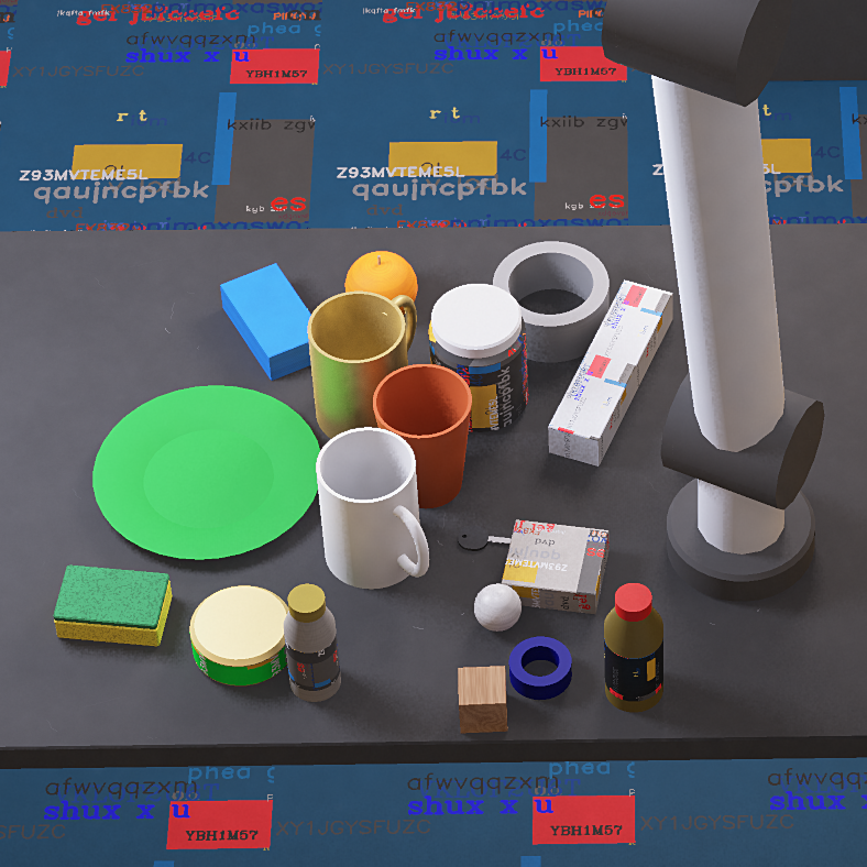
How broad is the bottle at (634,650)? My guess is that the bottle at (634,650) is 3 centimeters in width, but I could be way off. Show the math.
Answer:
Depth ≈ 323.1 cm
Edge pixels: (604, 648), (662, 648)
Apparent span = 662 − 604 = 58 px
Focal length ≈ 3970 px
True span = depth × apparent span ÷ focal length = 323.1 × 58 ÷ 3970 = 4.7 cm
